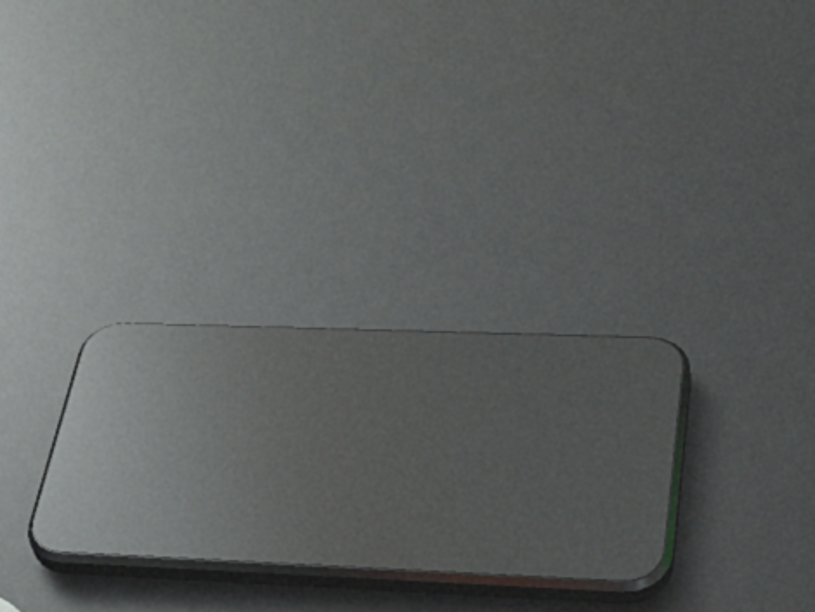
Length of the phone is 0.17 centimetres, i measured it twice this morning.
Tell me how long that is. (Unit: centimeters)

0.17 centimetres can't be right. It looks like about 15.5 centimetres.

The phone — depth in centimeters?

58.1 centimetres.

